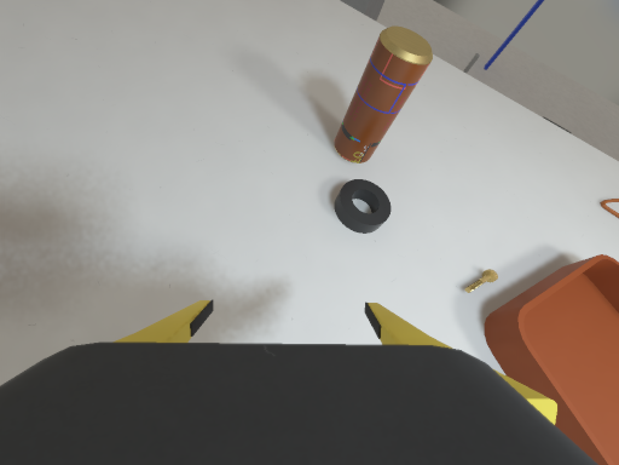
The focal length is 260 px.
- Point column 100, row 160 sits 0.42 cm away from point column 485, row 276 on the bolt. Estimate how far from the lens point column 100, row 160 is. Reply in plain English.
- The depth is 0.252 meters.
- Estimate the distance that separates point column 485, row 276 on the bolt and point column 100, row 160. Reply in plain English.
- 0.42 cm can't be right. It looks like about 0.417 meters.
